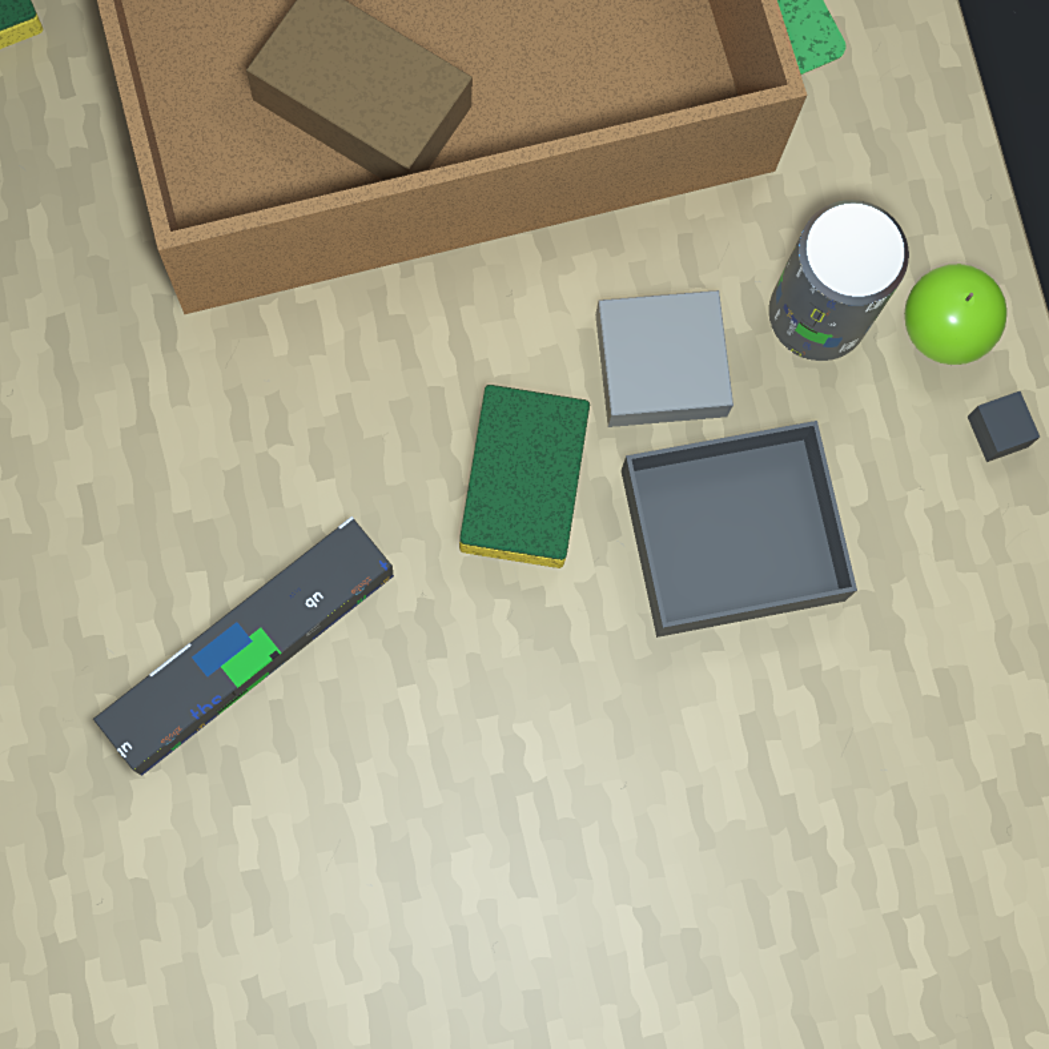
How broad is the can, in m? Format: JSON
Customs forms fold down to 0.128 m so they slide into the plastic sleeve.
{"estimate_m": 0.063}
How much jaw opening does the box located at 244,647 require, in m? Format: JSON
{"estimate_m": 0.045}
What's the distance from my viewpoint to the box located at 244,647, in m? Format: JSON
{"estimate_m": 1.205}
